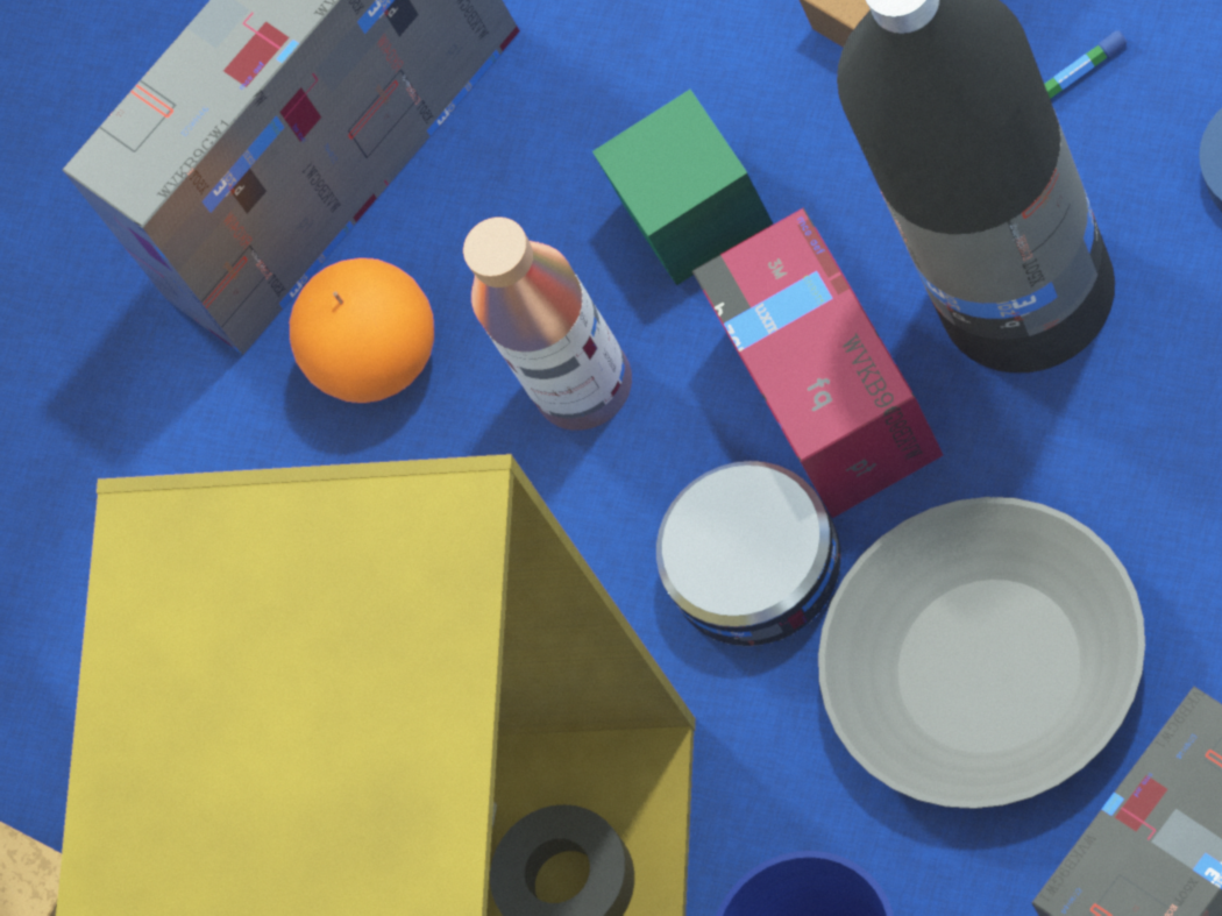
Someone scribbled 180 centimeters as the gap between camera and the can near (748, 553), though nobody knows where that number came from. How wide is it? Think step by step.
Distance from the camera ≈ 225.9 cm
Opposite edges: (675, 603), (822, 504)
Apparent size = √((822 - 675)² + (603 - 504)²) = 177 px
Focal length ≈ 4750 px
Physical size = distance from the camera · apparent size / focal length = 225.9 · 177 / 4750 = 8.4 cm
